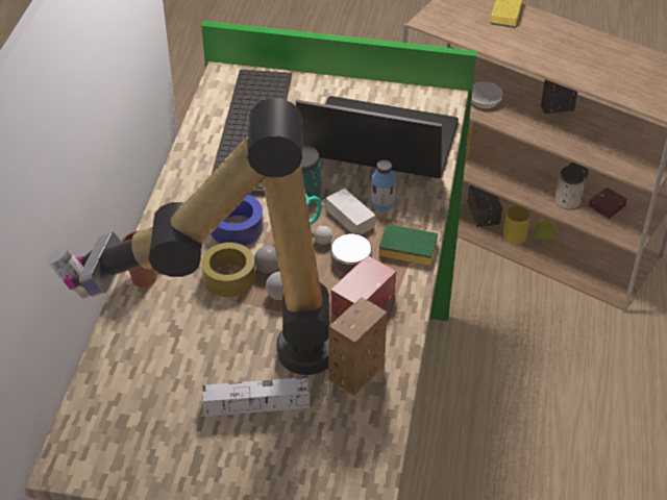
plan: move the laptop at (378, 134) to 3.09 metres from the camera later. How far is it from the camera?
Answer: 2.59 metres
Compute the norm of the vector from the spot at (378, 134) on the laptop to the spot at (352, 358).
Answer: 0.61 metres
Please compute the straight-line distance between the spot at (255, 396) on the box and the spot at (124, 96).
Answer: 0.87 metres
